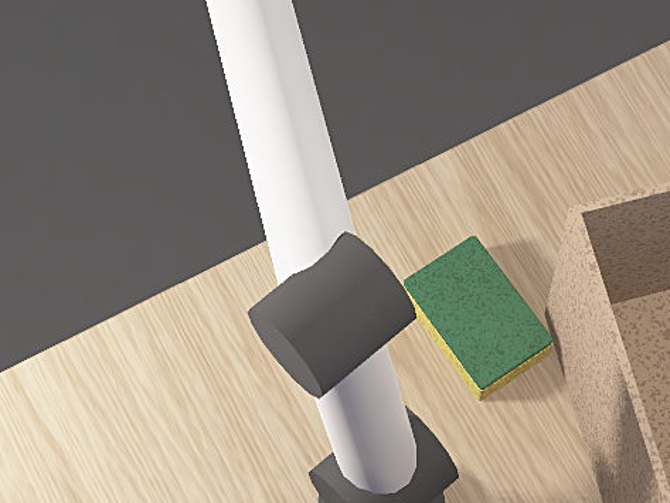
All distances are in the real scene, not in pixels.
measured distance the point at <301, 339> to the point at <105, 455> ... 0.4 meters
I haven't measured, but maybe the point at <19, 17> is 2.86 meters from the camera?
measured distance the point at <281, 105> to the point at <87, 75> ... 1.35 meters
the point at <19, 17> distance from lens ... 2.92 meters
